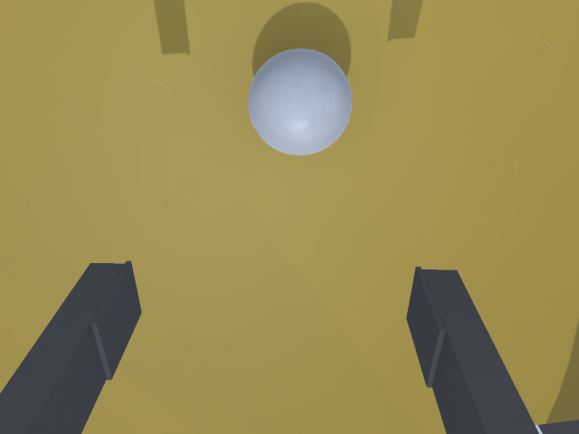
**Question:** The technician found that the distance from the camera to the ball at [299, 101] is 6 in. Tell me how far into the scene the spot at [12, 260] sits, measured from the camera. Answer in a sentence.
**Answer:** Seen from the camera, the spot at [12, 260] lies at a depth of 8.9 in.

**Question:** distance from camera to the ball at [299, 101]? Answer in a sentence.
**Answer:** The ball at [299, 101] sits 6 in from the camera.

